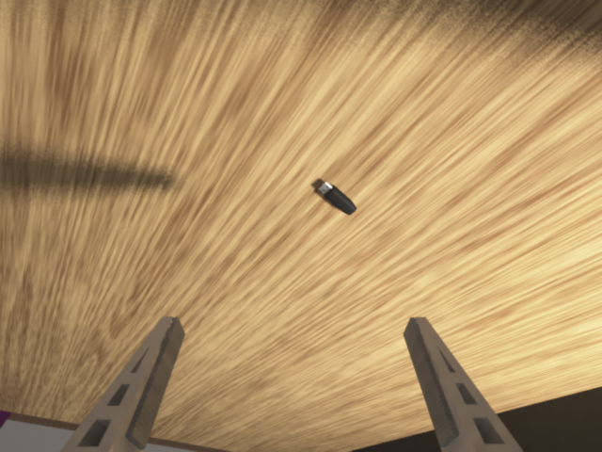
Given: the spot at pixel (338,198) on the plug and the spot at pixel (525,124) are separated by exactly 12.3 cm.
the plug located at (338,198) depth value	19.6 cm
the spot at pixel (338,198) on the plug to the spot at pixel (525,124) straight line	12.3 cm
